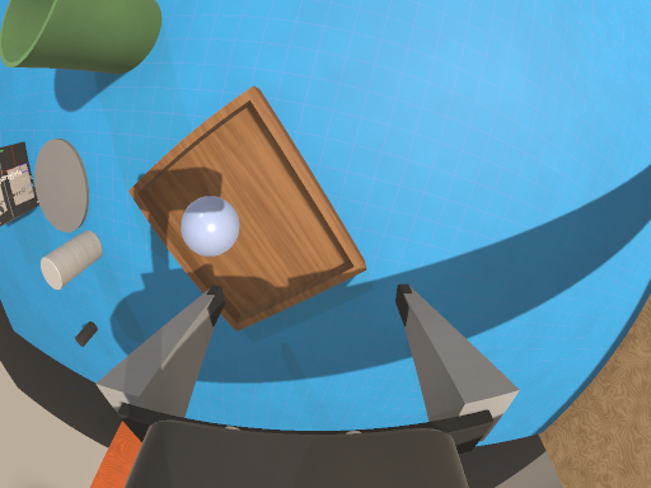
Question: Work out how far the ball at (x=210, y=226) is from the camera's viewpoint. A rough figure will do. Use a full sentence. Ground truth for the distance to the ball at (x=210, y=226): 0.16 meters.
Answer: The ball at (x=210, y=226) is at a depth of 0.16 meters.

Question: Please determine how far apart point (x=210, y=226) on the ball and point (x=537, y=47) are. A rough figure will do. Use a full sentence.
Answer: The direct distance between point (x=210, y=226) on the ball and point (x=537, y=47) works out to 0.28 meters.

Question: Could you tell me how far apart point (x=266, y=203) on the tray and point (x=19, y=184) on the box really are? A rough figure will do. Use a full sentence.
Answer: A straight line from point (x=266, y=203) on the tray to point (x=19, y=184) on the box would be 0.28 meters long.

